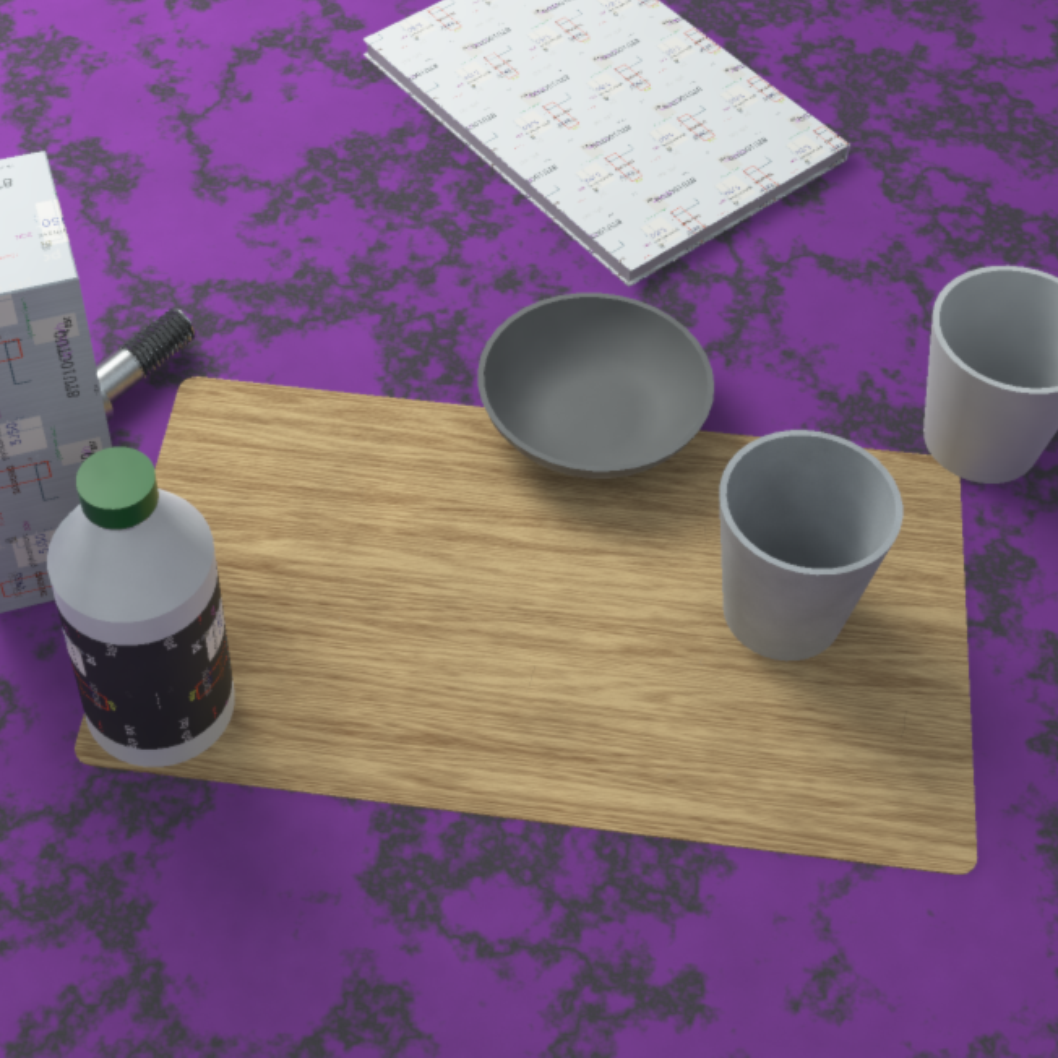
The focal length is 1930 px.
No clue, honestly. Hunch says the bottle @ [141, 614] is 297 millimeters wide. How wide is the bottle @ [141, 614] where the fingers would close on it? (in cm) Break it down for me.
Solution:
Depth: about 76.9 cm
Opposite edges: (61, 626), (219, 586)
Apparent span = sqrt((219 - 61)^2 + (626 - 586)^2) = 163 px
Actual span = depth * apparent span / focal length = 76.9 * 163 / 1930 = 6.5 cm
